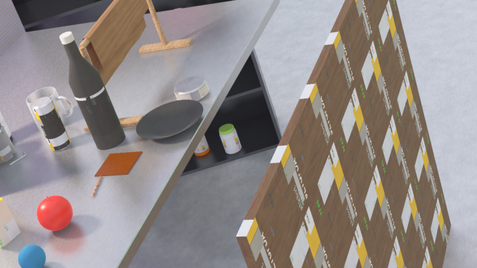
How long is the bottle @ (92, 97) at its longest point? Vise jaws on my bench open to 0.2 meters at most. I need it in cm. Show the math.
Depth: about 230.0 cm
Edges: (64, 33), (113, 147)
Apparent size = sqrt((113 - 64)^2 + (147 - 33)^2) = 124 px
Focal length: about 970 px
True size = depth * apparent size / focal length = 230.0 * 124 / 970 = 29.4 cm
